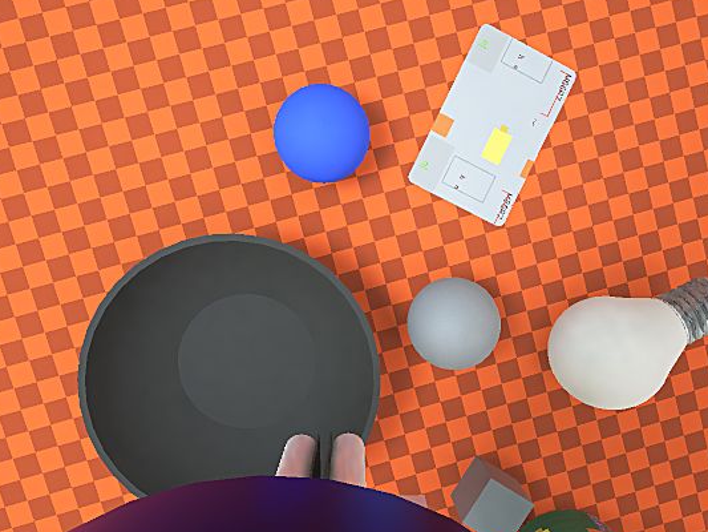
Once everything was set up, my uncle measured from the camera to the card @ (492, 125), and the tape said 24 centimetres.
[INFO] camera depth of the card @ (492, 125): 24 centimetres
